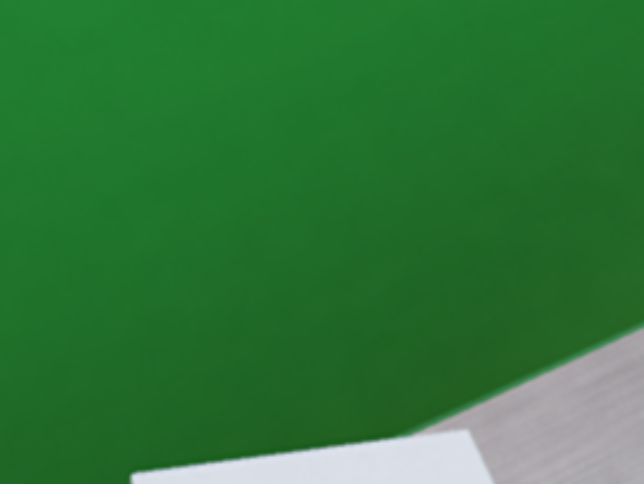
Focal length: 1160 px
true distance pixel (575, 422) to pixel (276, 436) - 32.5 inches
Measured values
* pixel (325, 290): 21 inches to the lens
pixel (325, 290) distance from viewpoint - 21 inches
